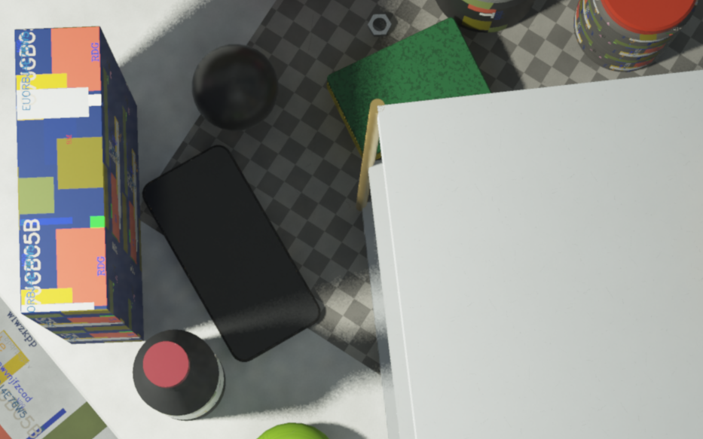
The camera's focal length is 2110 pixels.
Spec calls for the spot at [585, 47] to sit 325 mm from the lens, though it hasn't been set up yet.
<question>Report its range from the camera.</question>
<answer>Around 1639 mm.</answer>
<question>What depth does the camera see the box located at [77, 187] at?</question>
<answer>I'd estimate 1349 mm.</answer>
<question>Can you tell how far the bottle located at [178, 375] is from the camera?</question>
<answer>Roughly 1391 mm.</answer>
